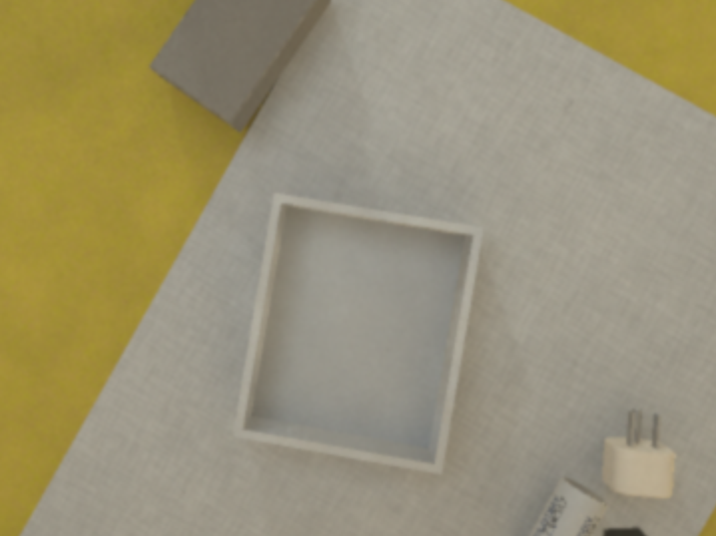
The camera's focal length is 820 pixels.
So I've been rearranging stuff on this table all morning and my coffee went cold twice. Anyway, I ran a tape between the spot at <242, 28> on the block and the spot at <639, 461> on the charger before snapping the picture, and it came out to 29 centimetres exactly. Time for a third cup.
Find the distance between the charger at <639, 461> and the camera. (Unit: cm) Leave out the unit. 41
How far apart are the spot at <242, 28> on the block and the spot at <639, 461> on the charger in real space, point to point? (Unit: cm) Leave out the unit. 29
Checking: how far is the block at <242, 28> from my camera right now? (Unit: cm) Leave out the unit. 40.1
